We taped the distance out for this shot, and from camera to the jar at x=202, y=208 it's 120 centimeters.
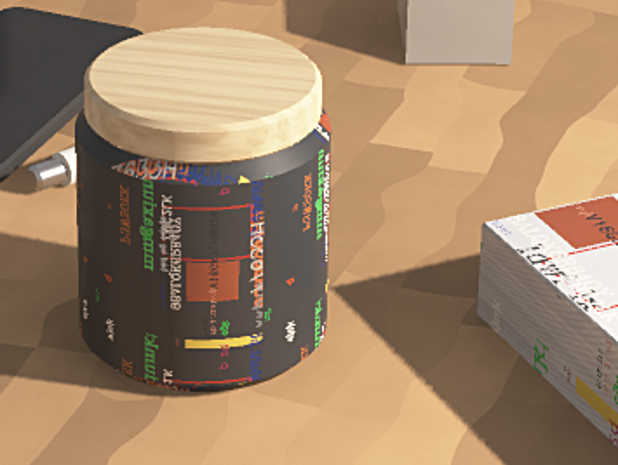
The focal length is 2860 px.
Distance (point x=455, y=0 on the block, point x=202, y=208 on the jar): 37.1 centimeters
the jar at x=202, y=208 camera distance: 120 centimeters
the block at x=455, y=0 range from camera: 153.1 centimeters
